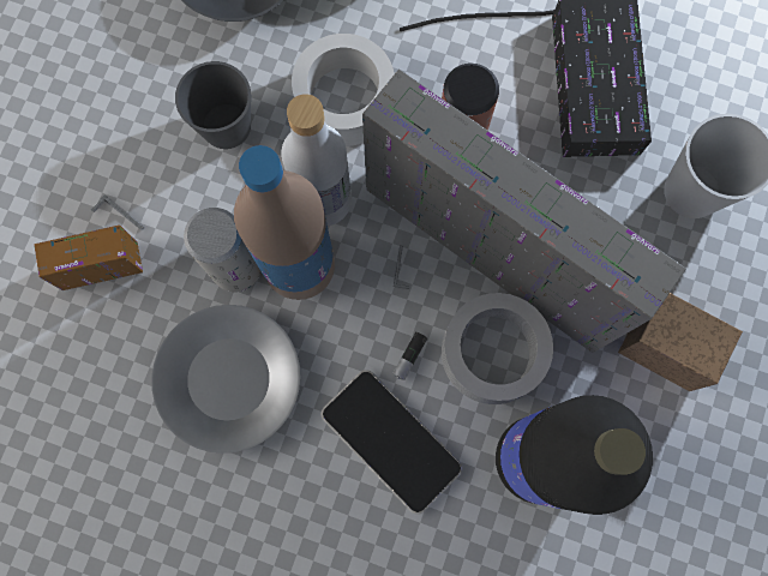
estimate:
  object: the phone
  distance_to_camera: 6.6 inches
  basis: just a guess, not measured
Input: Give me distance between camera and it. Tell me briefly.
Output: About 34.1 inches.
